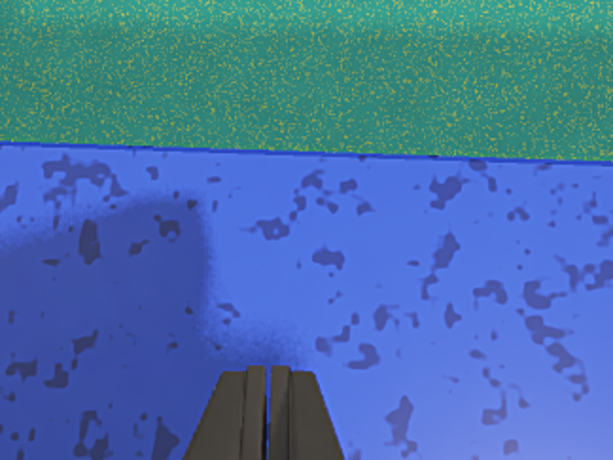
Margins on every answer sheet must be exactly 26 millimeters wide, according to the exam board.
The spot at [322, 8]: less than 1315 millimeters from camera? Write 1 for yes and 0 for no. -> 1
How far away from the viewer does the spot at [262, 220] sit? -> 178 millimeters or so.
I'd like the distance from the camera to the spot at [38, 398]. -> The camera is 171 millimeters from the spot at [38, 398].
